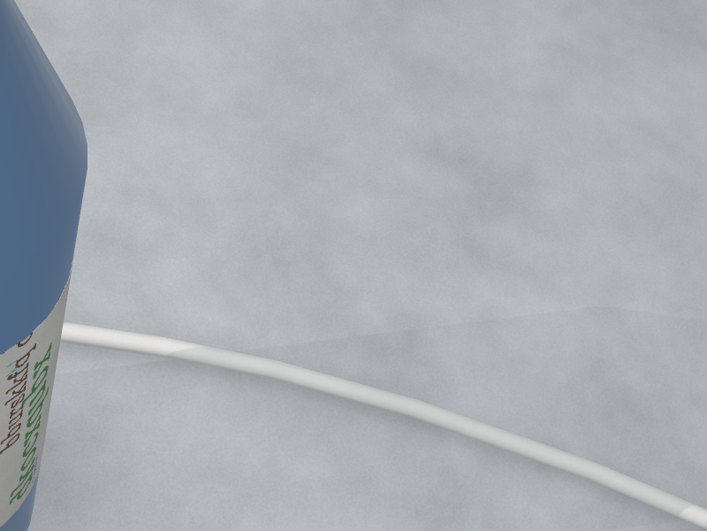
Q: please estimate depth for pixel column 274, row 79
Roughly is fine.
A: ~23 inches.
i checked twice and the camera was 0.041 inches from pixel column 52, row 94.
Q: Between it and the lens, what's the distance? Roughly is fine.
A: That 0.041 inches doesn't fit this picture. I'd estimate 11 inches.
